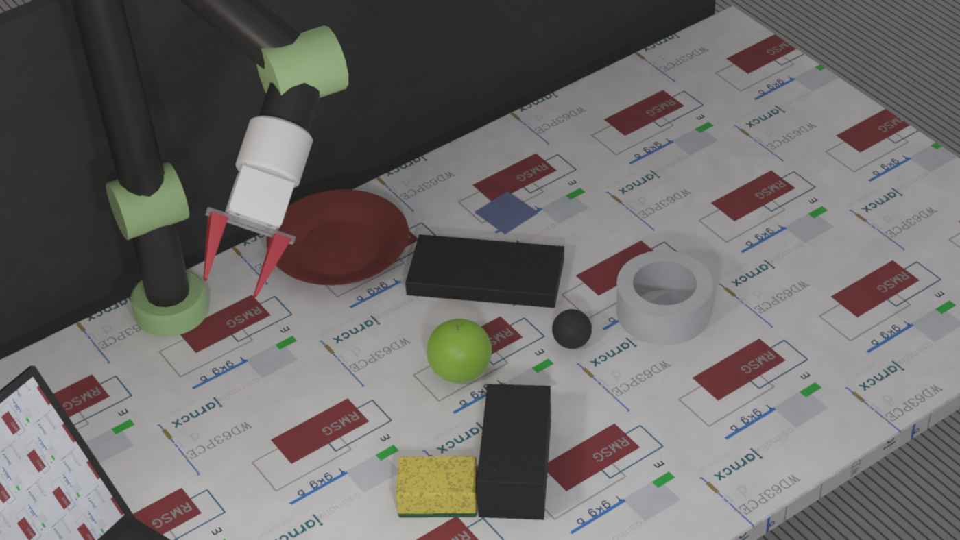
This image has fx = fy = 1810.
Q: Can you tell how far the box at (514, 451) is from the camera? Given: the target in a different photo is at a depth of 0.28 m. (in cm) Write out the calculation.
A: Physical size ≈ 15.4 cm
Endpoints: (509, 518), (518, 385)
Size in pixels = √((518 − 509)² + (518 − 385)²) = 133 px
Distance = focal length × physical size / size in pixels = 1810 × 15.4 / 133 = 209.6 cm
